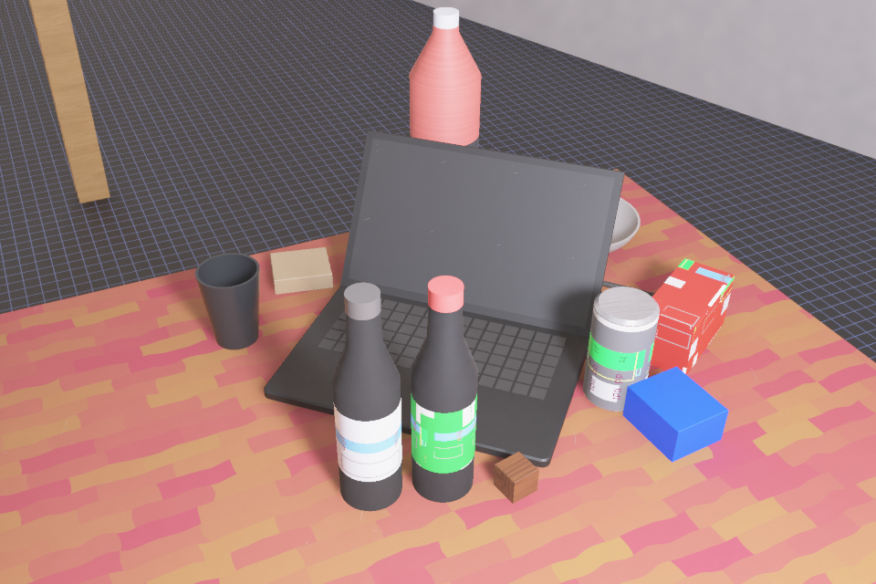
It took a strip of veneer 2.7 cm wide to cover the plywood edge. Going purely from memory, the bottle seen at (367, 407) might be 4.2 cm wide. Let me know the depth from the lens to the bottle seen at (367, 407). 80.1 cm
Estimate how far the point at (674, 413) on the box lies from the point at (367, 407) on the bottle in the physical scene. 32.3 cm
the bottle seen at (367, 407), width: 5.8 cm
